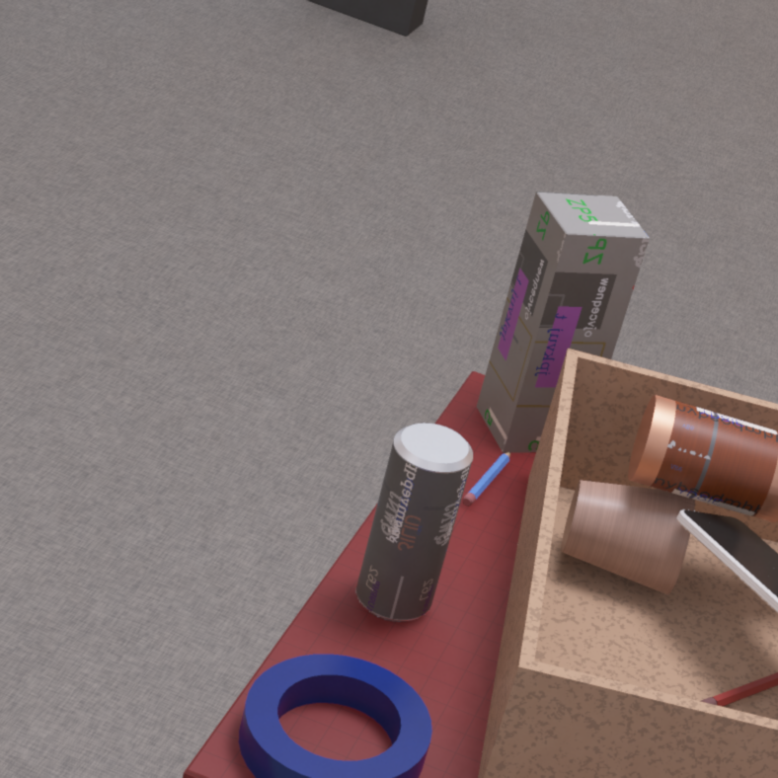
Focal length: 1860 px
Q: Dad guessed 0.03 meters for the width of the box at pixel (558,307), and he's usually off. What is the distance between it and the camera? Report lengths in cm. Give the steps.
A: Actual span ≈ 9.2 cm
Edge pixels: (504, 309), (616, 340)
Span in the image = √((616 - 504)² + (340 - 309)²) = 116 px
Depth = focal length × actual span / span in the image = 1860 × 9.2 / 116 = 147.5 cm
